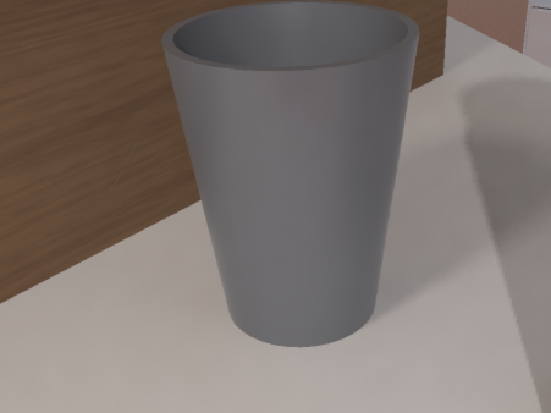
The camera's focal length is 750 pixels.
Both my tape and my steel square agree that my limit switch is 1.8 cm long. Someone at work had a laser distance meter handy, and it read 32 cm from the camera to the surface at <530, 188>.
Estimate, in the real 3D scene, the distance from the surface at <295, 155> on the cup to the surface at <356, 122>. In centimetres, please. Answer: 1.8 cm
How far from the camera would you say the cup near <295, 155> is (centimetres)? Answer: 19.4 cm
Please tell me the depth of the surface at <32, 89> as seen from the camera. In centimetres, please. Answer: 25.1 cm
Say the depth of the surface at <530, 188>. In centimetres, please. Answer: 32 cm
